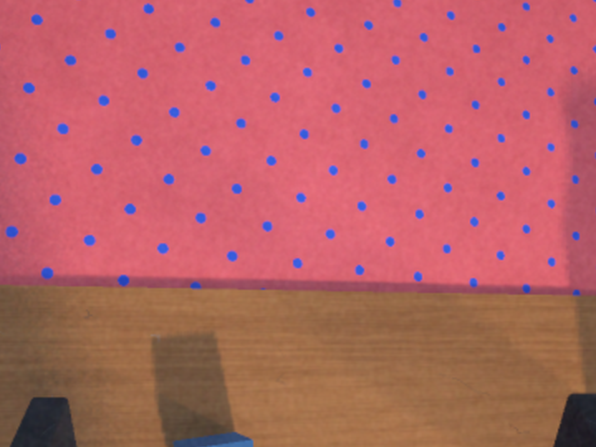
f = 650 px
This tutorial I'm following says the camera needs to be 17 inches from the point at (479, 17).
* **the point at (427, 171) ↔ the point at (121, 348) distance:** 6.3 inches
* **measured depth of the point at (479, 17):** 13.1 inches
